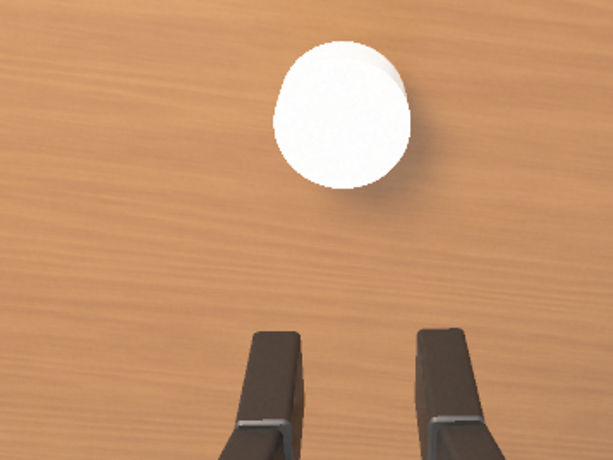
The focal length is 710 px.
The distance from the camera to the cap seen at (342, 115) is 26.1 centimeters.
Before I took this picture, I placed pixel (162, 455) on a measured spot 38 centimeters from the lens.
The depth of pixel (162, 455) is 38 centimeters.
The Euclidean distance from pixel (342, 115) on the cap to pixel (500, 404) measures 18 centimeters.
